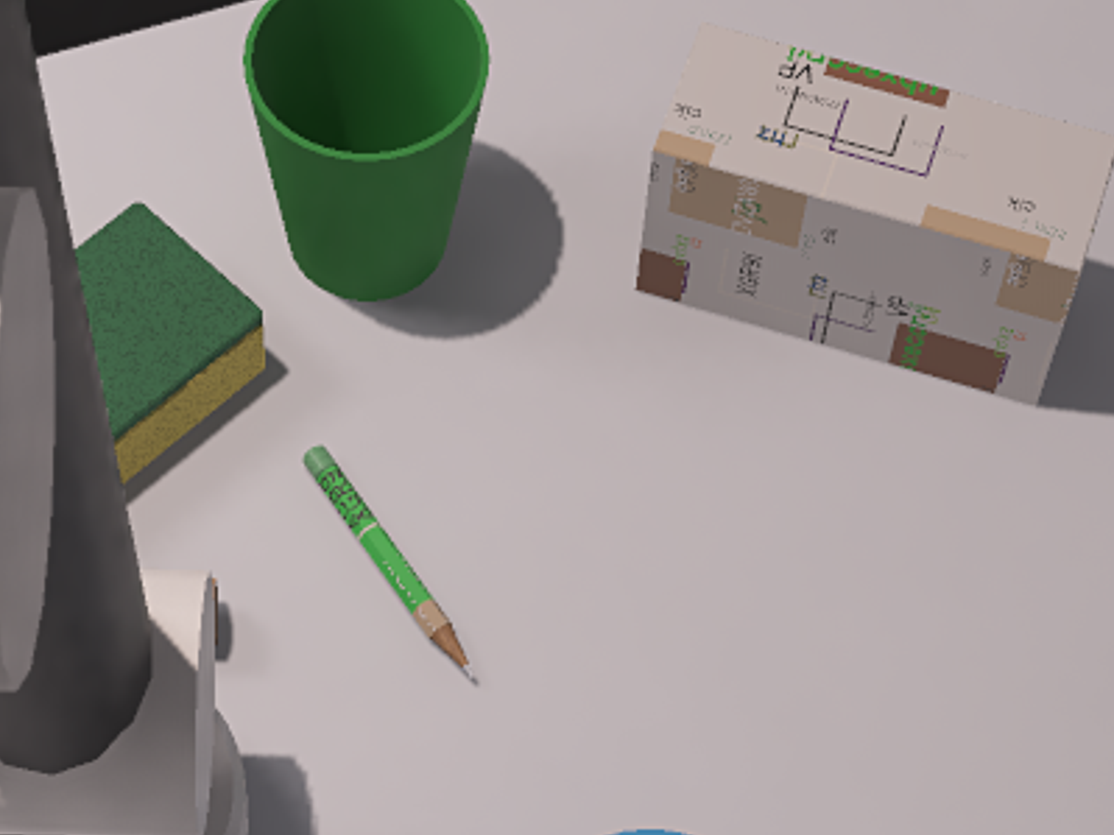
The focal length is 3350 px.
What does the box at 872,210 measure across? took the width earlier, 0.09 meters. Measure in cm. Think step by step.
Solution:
True size = 9.0 cm (from the question)
No estimate is needed, so the answer is 9.0 cm.
